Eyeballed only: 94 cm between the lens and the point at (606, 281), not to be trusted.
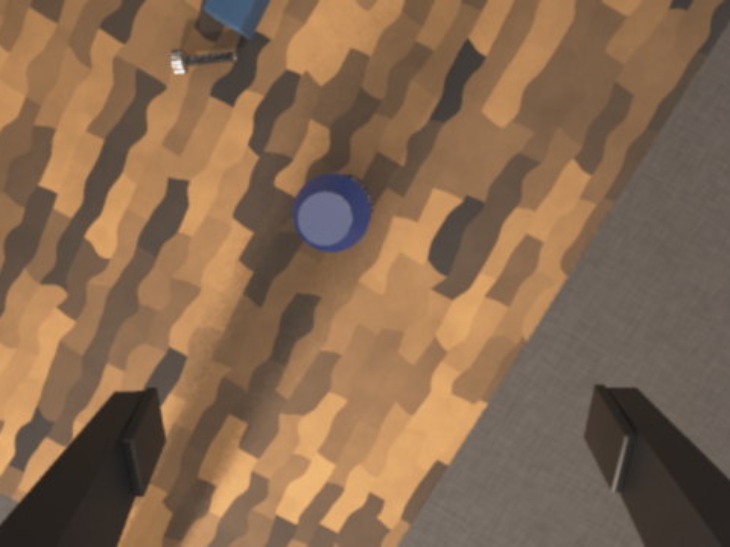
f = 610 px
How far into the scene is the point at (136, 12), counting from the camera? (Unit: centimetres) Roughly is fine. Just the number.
47
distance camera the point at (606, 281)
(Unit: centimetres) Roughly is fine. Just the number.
111
